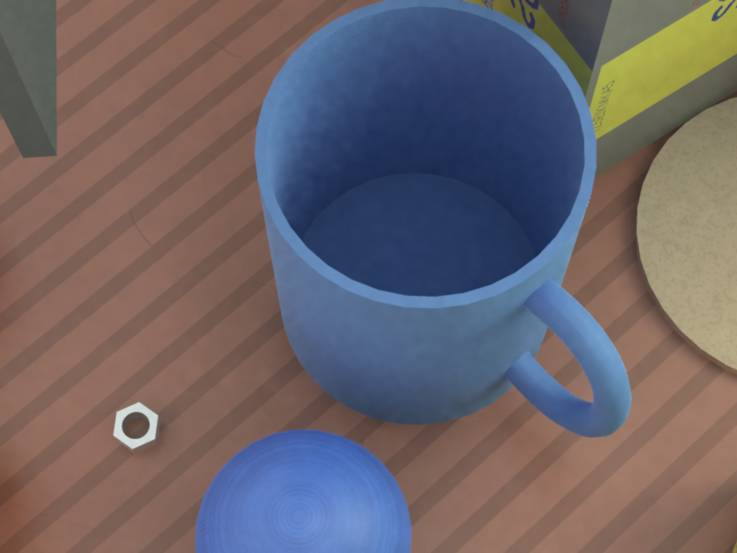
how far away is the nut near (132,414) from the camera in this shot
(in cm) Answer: ~48.4 centimeters
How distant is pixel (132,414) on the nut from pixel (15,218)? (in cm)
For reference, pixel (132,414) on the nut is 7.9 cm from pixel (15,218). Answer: 7.9 centimeters
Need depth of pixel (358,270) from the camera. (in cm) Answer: ~49.8 centimeters
